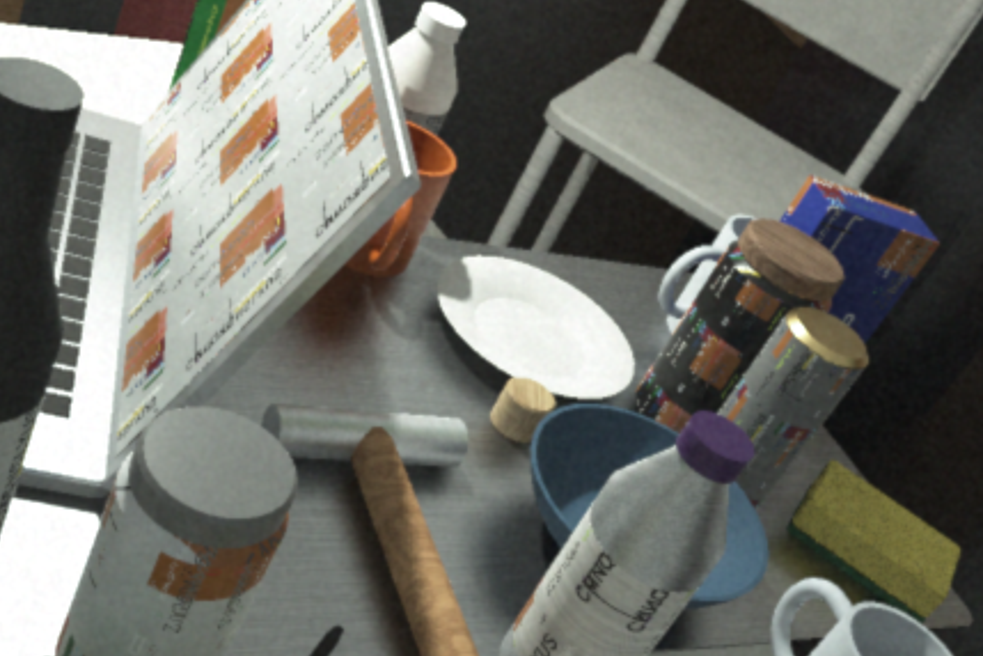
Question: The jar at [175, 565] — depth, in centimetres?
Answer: 43

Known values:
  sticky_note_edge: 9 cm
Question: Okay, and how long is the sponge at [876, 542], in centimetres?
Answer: 10

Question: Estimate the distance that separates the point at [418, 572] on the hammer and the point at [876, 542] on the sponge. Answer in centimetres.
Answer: 32

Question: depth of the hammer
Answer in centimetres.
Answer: 58

